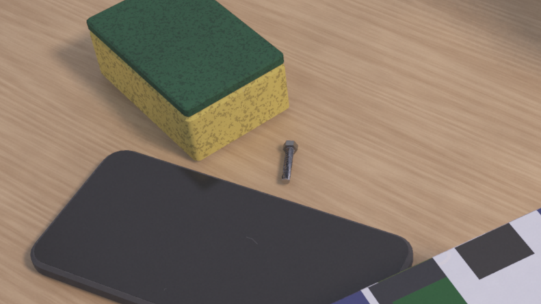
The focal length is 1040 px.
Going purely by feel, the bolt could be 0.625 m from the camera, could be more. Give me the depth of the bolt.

Around 0.484 m

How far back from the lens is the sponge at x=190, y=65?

Around 0.482 m

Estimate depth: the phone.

Around 0.446 m

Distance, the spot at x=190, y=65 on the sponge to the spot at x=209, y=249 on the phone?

Around 0.093 m

